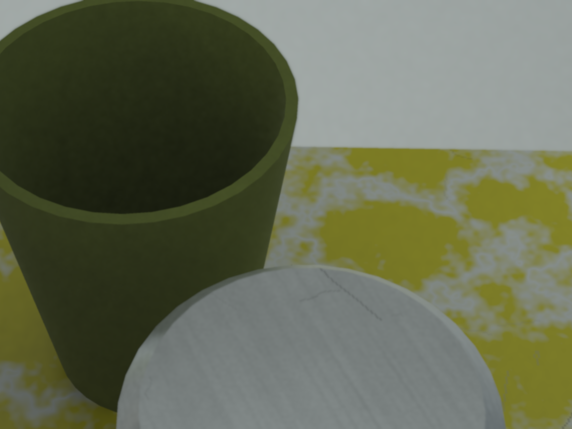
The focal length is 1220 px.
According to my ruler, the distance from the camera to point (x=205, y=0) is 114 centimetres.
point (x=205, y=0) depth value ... 114 centimetres
